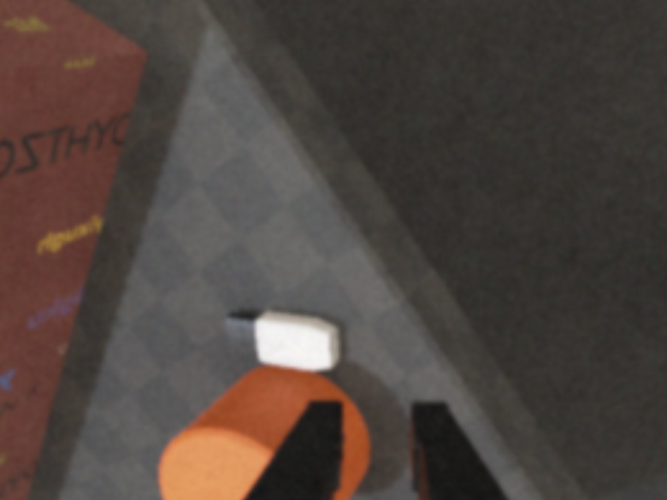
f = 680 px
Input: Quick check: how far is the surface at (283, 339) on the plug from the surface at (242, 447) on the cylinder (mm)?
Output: Straight-line distance, the surface at (283, 339) on the plug to the surface at (242, 447) on the cylinder: 36 millimeters.
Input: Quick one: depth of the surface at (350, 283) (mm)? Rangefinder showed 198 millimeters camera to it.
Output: The surface at (350, 283) is at a depth of 198 millimeters.
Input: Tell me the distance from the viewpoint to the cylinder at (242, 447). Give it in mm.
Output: Along the camera's viewing axis, the cylinder at (242, 447) is 180 millimeters out.
